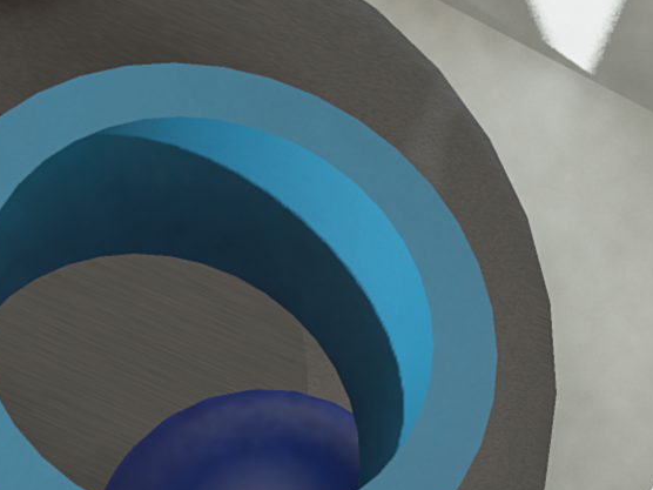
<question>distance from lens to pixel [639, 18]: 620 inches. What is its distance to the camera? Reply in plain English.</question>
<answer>It looks closer to 20 inches, so I'd double-check that 620 inches.</answer>
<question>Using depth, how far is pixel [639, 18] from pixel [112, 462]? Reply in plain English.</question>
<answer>roughly 6.1 inches</answer>
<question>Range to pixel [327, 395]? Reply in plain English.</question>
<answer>I'd say 19.3 inches.</answer>
